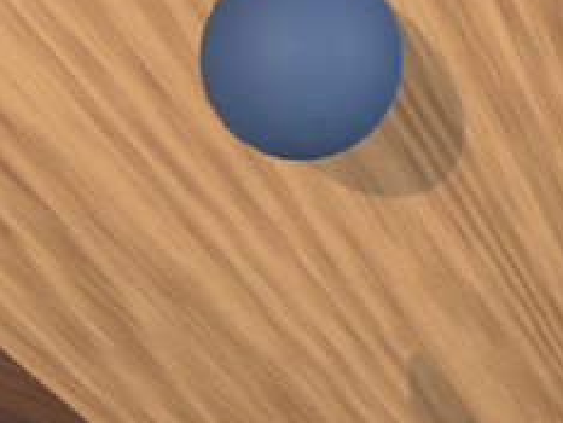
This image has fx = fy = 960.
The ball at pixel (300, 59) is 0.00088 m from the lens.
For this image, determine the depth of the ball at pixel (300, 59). That 0.00088 m doesn't fit this picture. I'd estimate 0.18 m.
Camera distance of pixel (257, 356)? 0.288 m
